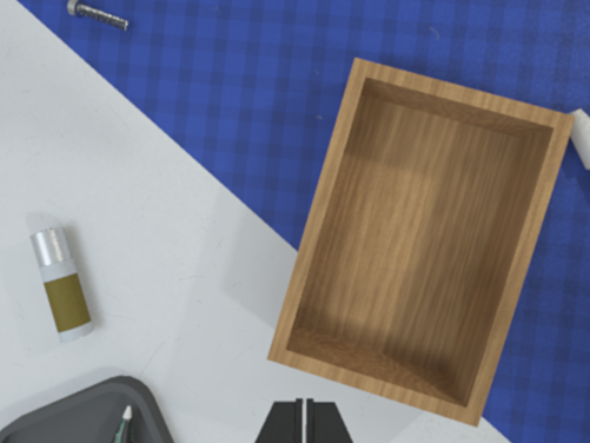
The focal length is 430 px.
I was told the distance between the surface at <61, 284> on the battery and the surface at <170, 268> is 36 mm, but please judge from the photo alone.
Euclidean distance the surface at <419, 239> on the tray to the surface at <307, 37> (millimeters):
134
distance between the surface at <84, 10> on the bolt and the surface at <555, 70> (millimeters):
272
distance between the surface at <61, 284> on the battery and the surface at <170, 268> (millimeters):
60
